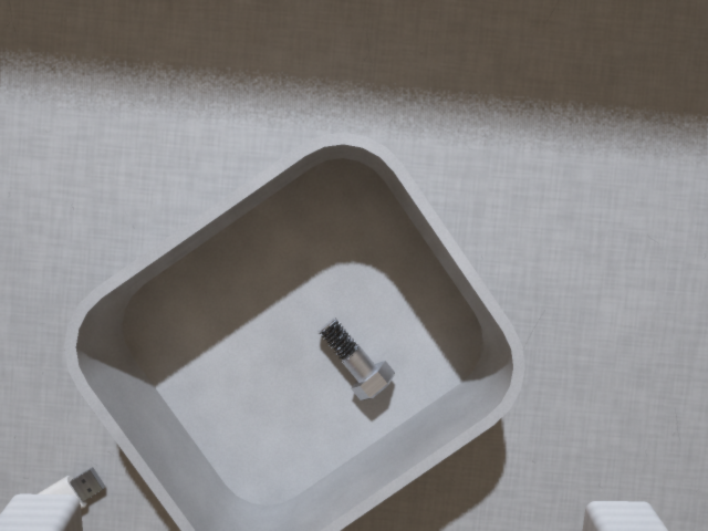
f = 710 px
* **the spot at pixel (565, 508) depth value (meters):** 0.36
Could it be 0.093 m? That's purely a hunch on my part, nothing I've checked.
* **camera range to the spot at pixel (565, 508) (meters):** 0.36
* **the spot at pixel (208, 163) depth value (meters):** 0.346
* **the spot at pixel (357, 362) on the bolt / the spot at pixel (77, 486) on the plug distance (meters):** 0.152
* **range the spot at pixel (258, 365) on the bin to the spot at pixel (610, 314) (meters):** 0.177
